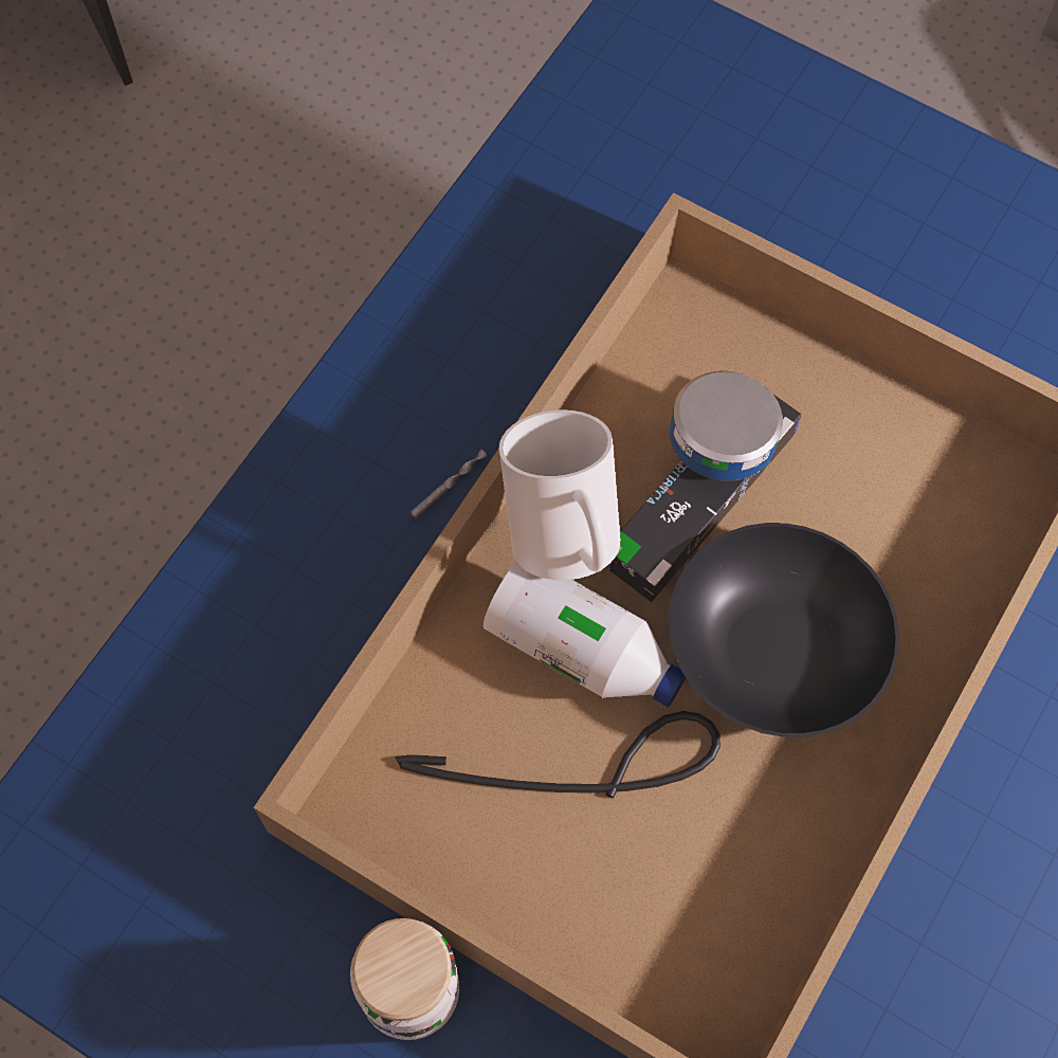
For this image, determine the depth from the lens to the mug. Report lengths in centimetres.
approximately 124.6 cm
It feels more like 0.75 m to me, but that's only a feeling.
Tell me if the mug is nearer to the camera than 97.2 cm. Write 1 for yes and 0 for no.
0
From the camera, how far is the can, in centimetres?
approximately 133.8 cm
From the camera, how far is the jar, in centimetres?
approximately 115.7 cm
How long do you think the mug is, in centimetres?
approximately 12.5 cm
